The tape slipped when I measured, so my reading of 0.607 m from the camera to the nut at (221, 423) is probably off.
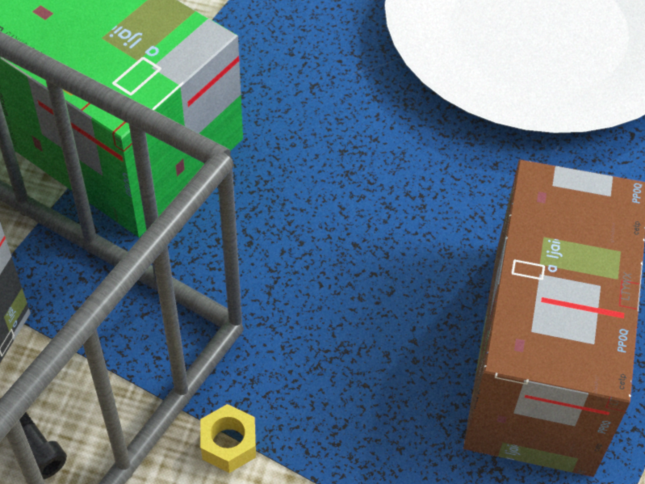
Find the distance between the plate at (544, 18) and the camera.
0.756 m
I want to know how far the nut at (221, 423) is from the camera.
0.595 m
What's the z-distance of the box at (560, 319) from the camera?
0.55 m
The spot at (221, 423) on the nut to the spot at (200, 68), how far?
0.177 m
